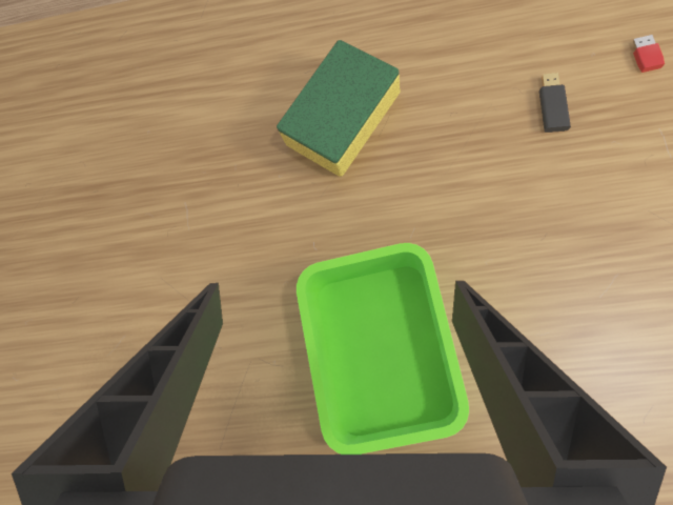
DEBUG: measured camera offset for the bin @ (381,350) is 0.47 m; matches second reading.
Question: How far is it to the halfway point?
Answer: 0.235 m

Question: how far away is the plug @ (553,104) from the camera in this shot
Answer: Roughly 0.493 m

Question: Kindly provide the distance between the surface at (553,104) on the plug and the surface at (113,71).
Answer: Roughly 0.489 m

